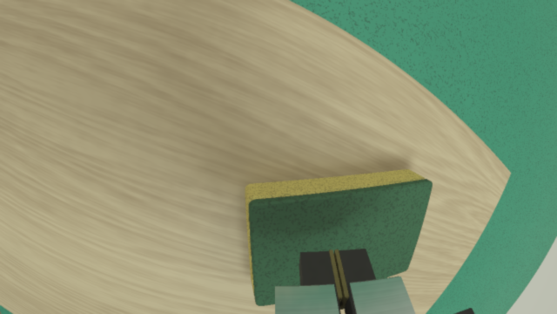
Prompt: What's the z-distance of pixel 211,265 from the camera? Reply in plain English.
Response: The depth is 0.148 m.

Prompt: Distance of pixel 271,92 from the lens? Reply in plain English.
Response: Roughly 0.125 m from the viewpoint.

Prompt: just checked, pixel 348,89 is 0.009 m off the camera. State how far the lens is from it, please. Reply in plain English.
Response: It looks closer to 0.133 m, so I'd double-check that 0.009 m.

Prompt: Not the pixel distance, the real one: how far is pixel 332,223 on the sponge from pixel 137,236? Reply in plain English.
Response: Around 0.117 m.

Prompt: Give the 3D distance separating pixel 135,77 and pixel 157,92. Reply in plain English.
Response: It's about 0.015 m.

